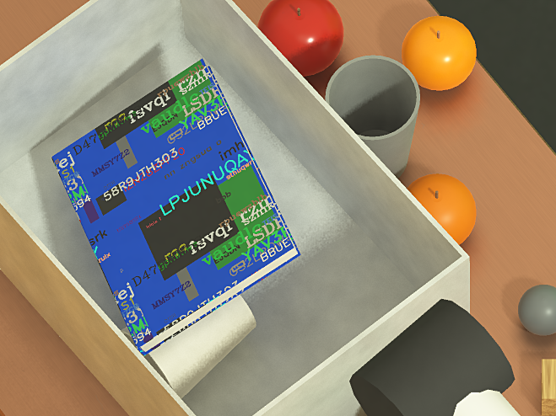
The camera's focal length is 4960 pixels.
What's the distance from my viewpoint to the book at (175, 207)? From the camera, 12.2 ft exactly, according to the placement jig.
12.2 ft
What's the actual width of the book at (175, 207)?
0.5 ft
